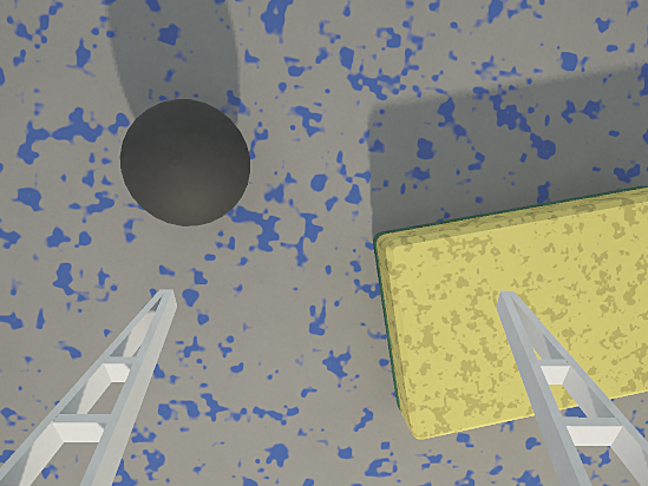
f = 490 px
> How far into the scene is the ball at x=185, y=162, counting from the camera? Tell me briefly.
Estimated at 140 mm.
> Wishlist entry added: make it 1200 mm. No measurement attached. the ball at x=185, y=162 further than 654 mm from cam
no
